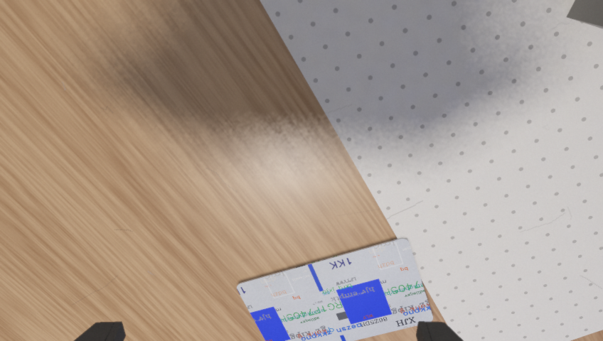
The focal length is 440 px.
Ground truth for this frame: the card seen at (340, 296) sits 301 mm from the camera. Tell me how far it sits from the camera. 301 mm.
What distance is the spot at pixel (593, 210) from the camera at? 267 mm.
